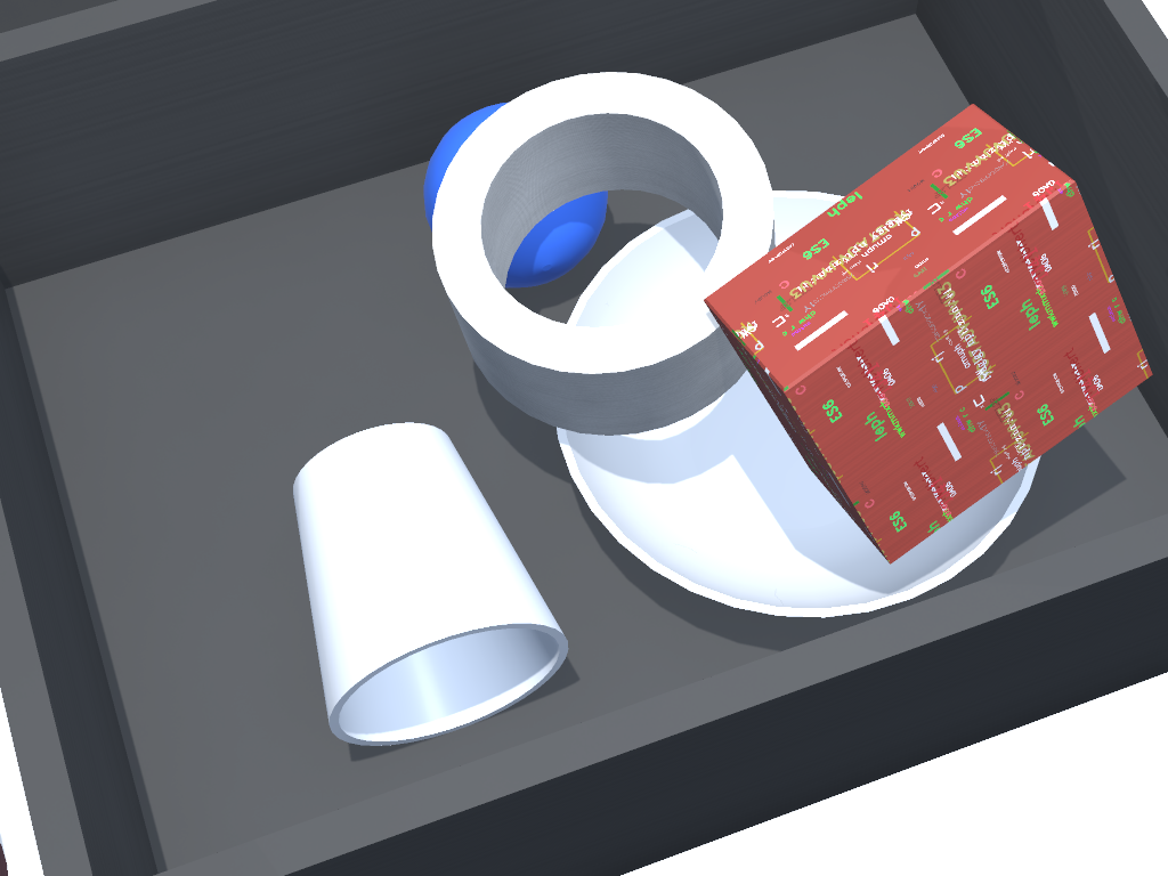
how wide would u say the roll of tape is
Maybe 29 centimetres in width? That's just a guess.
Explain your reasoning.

Depth ≈ 57.3 cm
Edges: (434, 212), (727, 280)
Span in the image = √((727 − 434)² + (280 − 212)²) = 301 px
Focal length ≈ 1850 px
Real span = depth × span in the image / focal length = 57.3 × 301 / 1850 = 9.3 cm
